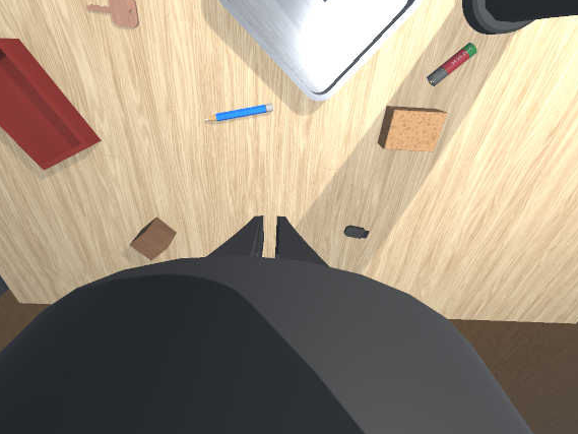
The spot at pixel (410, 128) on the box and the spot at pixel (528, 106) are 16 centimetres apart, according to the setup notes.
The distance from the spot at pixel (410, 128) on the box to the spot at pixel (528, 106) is 16 centimetres.
